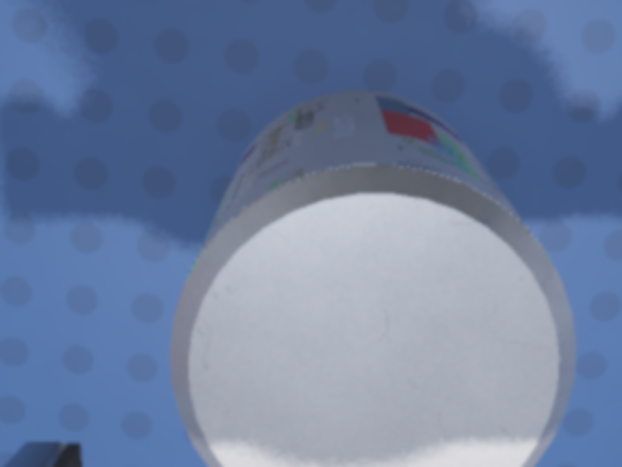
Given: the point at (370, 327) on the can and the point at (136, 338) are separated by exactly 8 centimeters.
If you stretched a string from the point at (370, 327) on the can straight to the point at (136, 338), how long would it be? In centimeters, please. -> 8 centimeters
